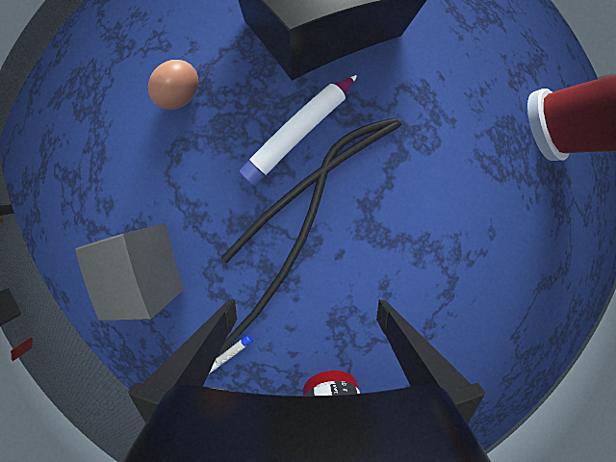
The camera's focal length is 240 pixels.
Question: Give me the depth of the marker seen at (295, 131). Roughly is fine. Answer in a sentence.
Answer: The marker seen at (295, 131) has a depth from the camera of 15 centimeters.

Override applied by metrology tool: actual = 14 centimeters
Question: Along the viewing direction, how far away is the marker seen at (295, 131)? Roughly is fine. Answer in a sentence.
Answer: The distance from the camera to the marker seen at (295, 131) is 14 centimeters.

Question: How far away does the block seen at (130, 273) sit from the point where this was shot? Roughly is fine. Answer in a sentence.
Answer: Along the camera's viewing axis, the block seen at (130, 273) is 11 centimeters out.

